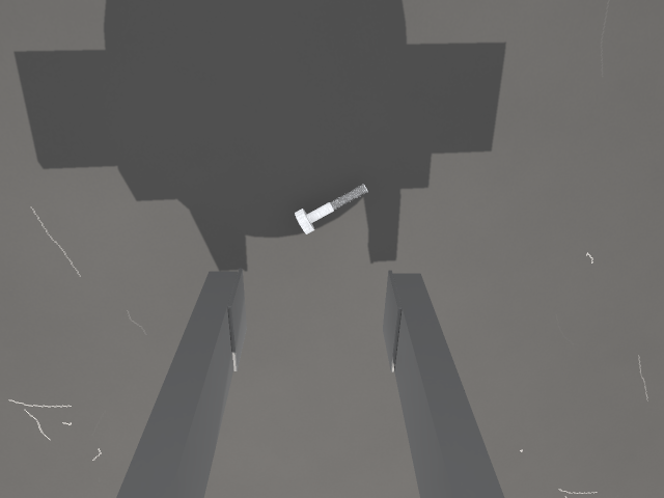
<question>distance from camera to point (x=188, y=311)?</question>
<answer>14.5 cm</answer>
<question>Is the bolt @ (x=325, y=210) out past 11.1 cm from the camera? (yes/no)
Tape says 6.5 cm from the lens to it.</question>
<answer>no</answer>
